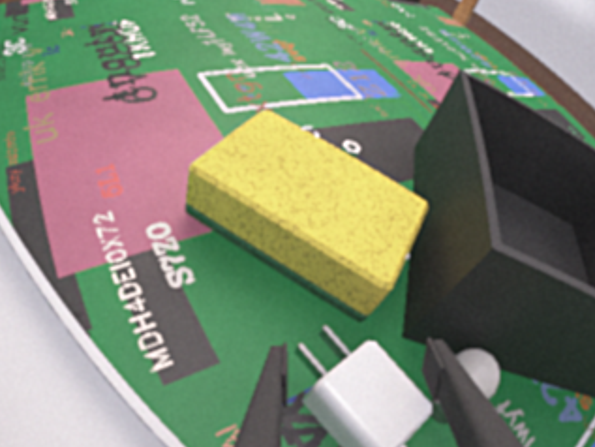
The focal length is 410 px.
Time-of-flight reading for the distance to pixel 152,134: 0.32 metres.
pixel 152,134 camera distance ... 0.32 metres.
